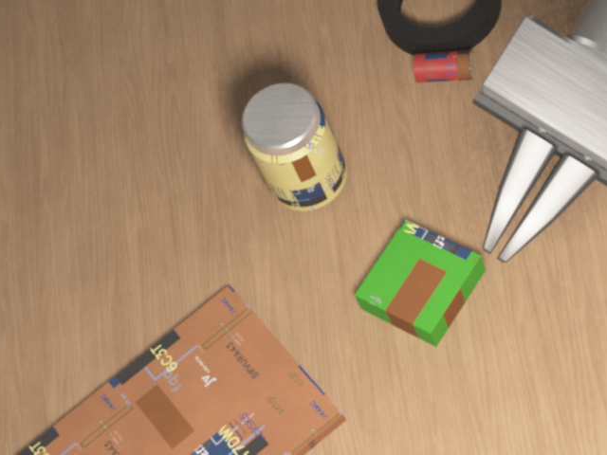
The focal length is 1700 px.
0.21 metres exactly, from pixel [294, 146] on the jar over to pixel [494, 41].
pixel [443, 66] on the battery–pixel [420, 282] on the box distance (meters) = 0.187
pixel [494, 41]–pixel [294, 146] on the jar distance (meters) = 0.21
